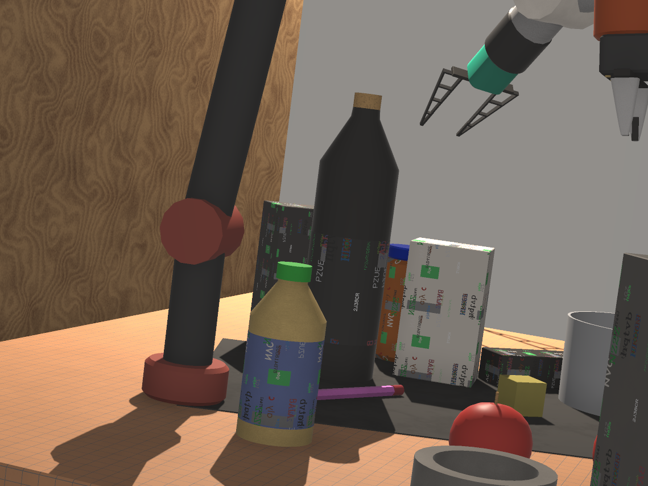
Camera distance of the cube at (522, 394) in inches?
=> ~53.2 in.
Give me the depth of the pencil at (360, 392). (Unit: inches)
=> ~52.8 in.
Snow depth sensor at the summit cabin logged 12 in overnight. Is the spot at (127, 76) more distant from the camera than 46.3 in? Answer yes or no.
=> Yes.
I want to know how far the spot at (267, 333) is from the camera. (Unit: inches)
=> ~43.5 in.
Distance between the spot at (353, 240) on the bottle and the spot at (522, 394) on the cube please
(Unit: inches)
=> ~9.5 in.
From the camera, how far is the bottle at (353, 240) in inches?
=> ~55.4 in.
